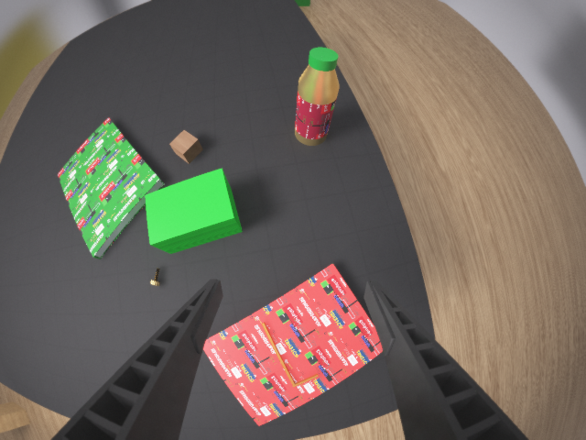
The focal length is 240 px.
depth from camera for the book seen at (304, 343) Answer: 22.8 centimetres
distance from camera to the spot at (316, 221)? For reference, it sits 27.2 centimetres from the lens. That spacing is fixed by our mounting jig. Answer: 27.2 centimetres
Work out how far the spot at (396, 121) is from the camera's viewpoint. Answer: 124.4 centimetres
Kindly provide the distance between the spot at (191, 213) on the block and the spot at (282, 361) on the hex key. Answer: 17.3 centimetres
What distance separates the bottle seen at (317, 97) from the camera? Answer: 22.1 centimetres
